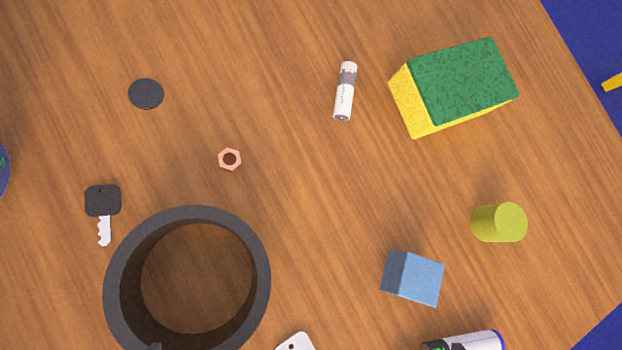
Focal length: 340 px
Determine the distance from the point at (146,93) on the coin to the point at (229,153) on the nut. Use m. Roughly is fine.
0.08 m
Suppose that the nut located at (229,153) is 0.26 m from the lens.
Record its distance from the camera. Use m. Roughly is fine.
0.26 m
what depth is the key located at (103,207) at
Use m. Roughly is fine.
0.24 m
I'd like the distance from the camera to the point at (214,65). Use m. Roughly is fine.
0.28 m
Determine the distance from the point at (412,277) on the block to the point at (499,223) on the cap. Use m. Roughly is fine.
0.09 m
